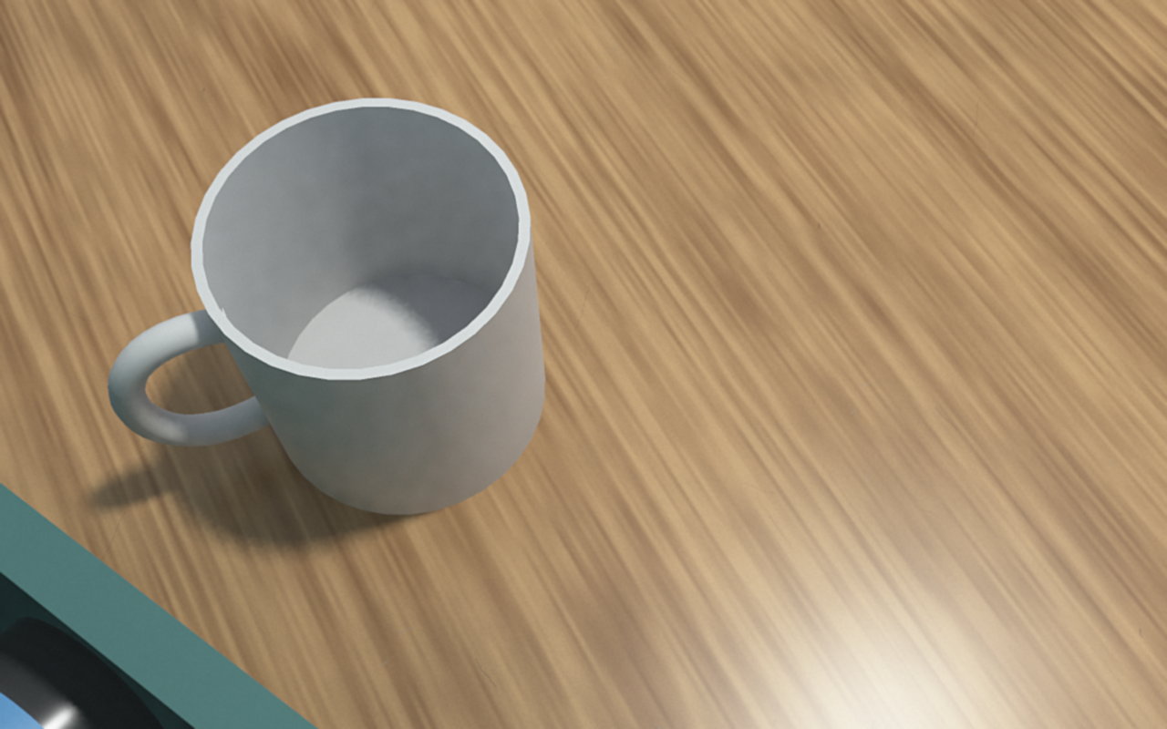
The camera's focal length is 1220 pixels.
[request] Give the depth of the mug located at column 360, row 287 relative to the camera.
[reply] 42.5 centimetres
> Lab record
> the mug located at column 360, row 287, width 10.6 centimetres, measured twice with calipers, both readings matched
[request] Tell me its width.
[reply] 10.6 centimetres
